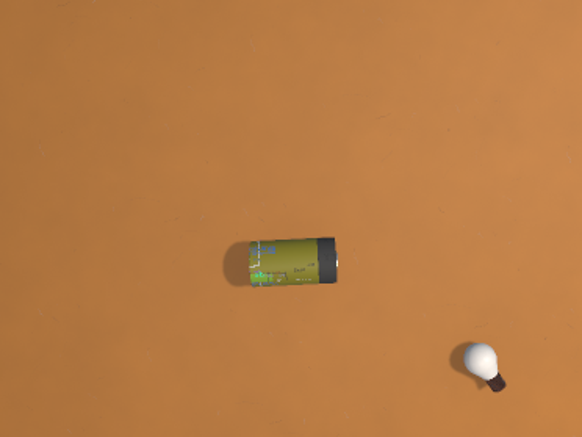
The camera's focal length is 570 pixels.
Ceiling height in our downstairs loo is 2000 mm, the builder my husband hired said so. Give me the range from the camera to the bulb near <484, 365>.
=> 411 mm
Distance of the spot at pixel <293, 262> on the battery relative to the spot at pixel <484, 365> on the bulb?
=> 157 mm
